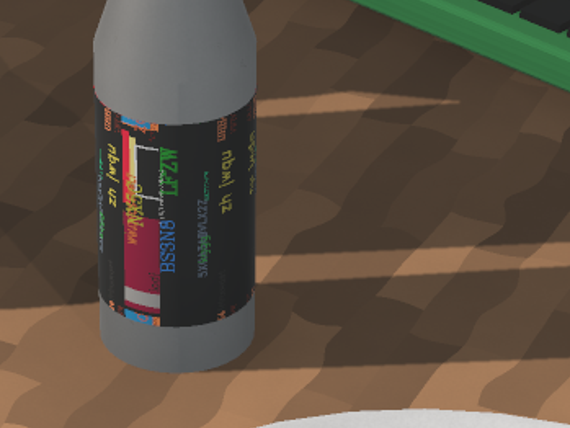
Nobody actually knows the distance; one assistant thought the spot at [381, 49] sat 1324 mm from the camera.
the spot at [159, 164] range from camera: 822 mm
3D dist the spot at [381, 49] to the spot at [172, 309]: 198 mm
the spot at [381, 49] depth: 1017 mm
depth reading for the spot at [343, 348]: 868 mm
